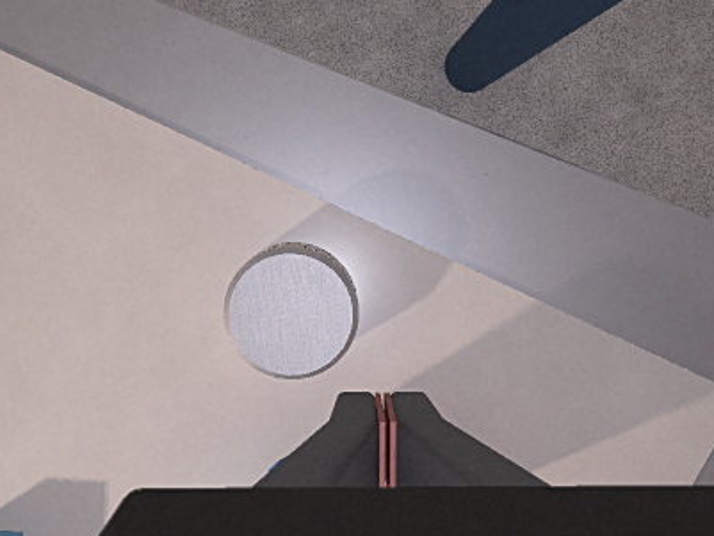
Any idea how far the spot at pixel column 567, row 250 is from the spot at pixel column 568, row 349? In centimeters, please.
6.9 cm
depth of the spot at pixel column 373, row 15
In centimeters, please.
104.5 cm
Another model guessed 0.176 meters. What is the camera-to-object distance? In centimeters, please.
104.5 cm
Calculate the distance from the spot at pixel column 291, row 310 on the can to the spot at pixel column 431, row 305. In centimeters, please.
9.9 cm
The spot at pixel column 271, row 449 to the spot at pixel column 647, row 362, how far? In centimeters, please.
26.7 cm
